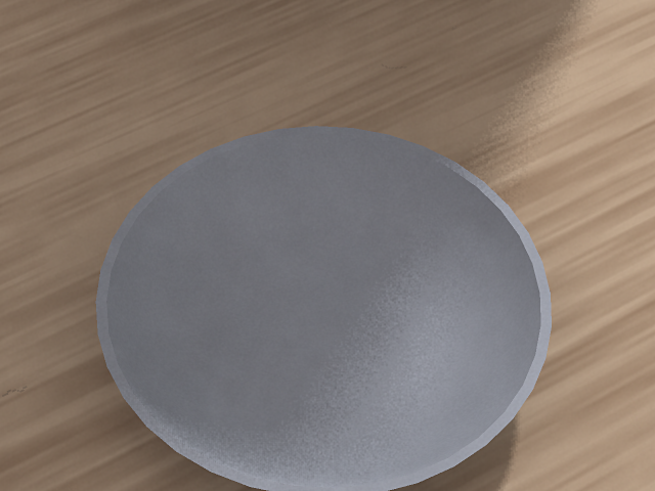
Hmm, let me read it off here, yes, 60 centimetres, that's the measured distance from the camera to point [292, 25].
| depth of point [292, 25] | 60 centimetres. |
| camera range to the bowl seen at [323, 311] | 52 centimetres. |
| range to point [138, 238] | 52 centimetres. |
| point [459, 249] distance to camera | 53 centimetres. |
